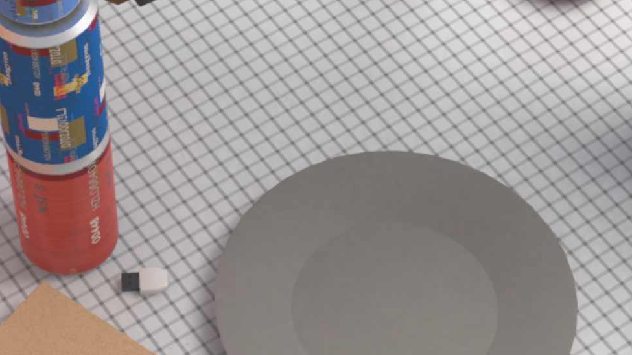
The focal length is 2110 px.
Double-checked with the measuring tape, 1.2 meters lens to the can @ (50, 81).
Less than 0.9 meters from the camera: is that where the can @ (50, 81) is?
Nope
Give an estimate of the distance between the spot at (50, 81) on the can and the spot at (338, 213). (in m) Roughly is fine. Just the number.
0.3
